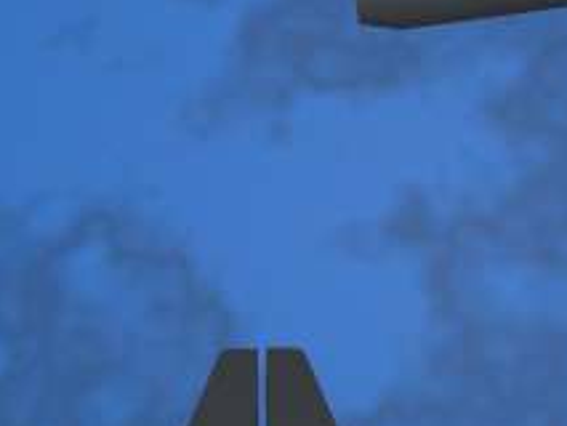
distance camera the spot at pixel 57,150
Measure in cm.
14.7 centimetres

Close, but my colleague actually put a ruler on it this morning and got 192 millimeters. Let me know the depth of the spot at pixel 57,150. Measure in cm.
19.2 centimetres

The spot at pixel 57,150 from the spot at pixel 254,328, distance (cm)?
6.2 centimetres

